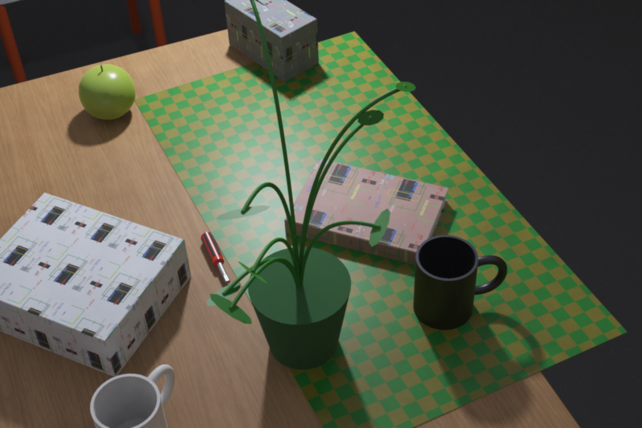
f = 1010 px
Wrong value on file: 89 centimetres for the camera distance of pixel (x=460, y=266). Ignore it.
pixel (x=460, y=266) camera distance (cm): 112.2
